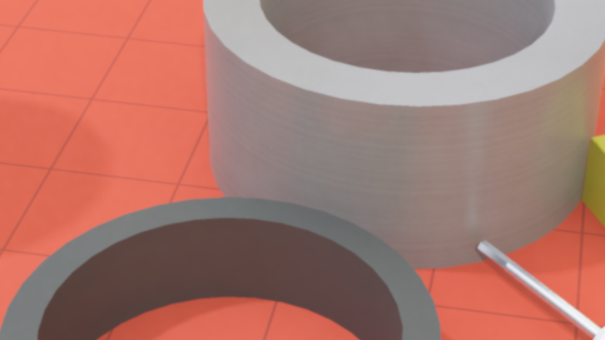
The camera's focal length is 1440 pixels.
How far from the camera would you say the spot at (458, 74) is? Its depth is about 338 millimetres.
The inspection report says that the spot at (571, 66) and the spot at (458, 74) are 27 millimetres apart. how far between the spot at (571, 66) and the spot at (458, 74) 27 millimetres
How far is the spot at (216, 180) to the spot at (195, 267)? I get 47 millimetres.
